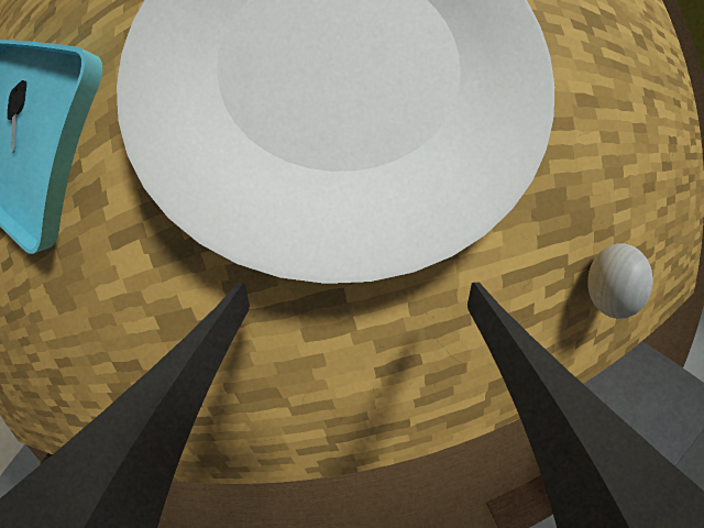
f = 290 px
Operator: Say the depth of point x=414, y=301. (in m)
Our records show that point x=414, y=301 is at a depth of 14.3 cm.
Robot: 0.143 m
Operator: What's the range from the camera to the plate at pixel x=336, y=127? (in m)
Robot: roughly 0.114 m
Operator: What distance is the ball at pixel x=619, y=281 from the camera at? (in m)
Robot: roughly 0.114 m
